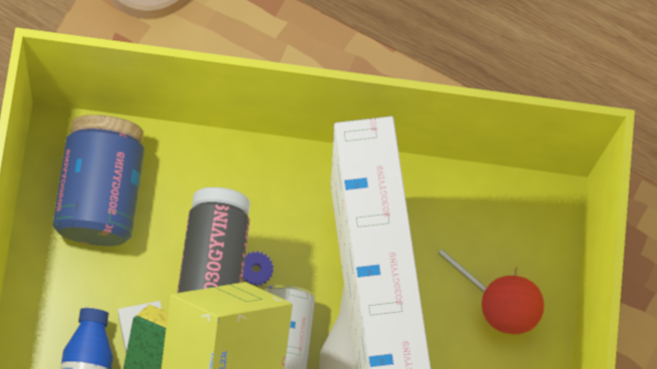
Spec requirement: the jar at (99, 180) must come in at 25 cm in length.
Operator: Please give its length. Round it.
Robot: 13 cm
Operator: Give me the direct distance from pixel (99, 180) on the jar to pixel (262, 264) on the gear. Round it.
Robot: 19 cm
